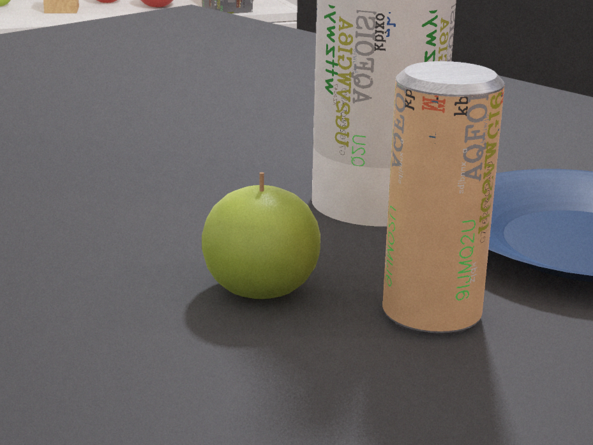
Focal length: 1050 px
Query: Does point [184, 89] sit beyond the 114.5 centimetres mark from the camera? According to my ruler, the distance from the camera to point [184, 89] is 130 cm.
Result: Yep.
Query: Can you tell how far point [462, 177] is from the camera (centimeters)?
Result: Depth: 67.3 centimetres.
